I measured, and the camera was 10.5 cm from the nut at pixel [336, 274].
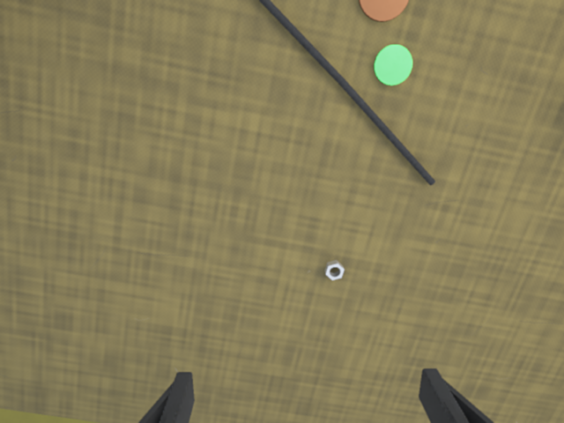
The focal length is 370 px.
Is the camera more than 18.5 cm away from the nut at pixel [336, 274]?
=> No.
